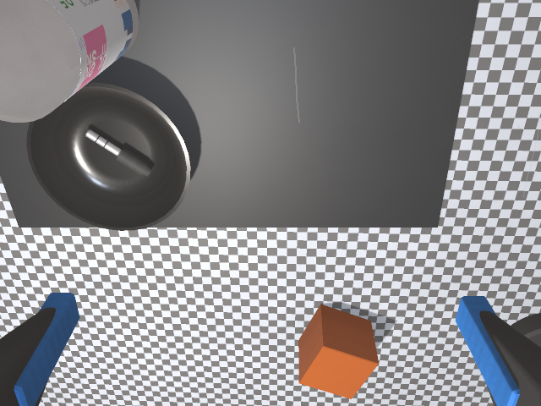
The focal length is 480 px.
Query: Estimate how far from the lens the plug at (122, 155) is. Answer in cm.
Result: about 38.3 centimeters
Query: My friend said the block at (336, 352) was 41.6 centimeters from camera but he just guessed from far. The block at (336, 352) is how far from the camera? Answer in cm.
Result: about 43.2 centimeters
